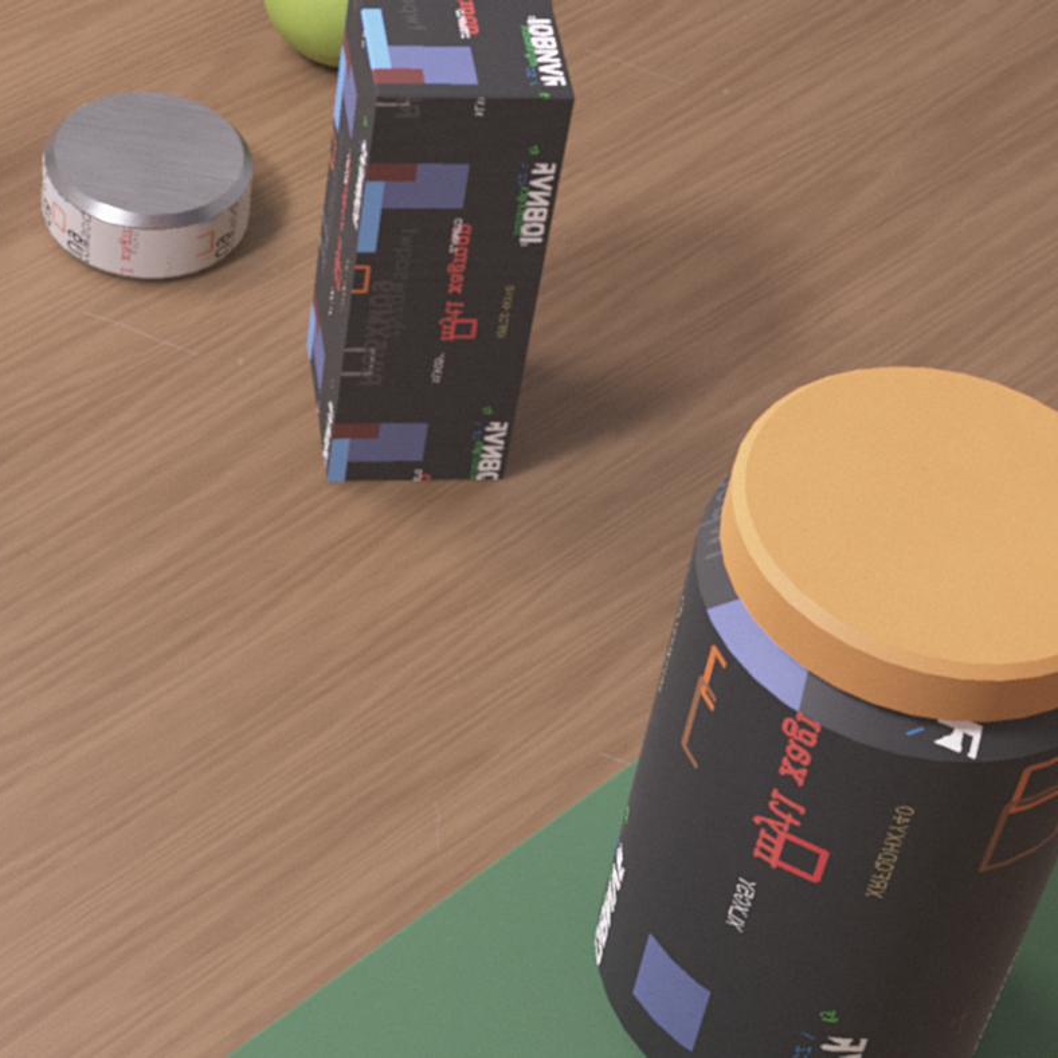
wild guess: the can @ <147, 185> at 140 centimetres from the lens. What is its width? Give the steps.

Distance from the camera ≈ 123.4 cm
Opposite edges: (44, 182), (250, 188)
Size in the image = sqrt((250 - 44)^2 + (188 - 182)^2) = 206 px
Focal length ≈ 3070 px
Actual size = distance from the camera * size in the image / focal length = 123.4 * 206 / 3070 = 8.3 cm
